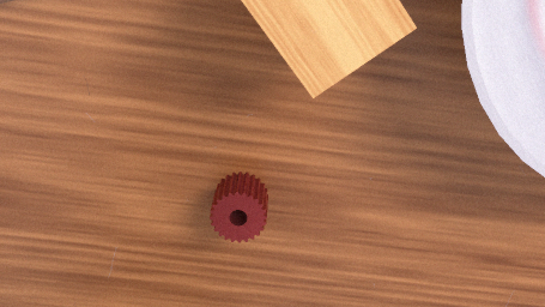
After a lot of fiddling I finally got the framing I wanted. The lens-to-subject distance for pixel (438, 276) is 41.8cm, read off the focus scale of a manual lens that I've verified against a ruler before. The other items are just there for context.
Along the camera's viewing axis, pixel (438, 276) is 41.8cm out.
